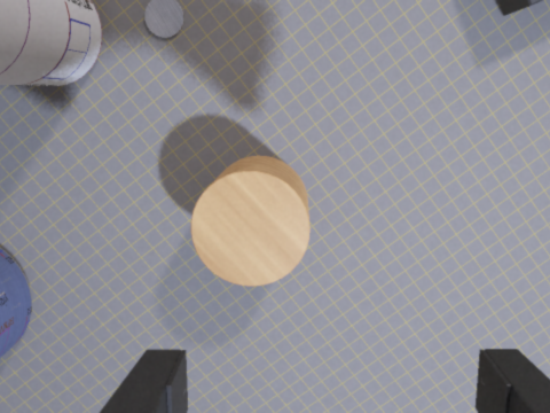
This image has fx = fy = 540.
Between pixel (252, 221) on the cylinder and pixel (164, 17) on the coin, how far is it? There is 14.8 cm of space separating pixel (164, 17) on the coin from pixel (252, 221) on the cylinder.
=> 14.8 cm
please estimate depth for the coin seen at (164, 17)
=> ~34.6 cm
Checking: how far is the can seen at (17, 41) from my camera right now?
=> ~25.2 cm
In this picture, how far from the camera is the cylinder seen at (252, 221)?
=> ~29.8 cm
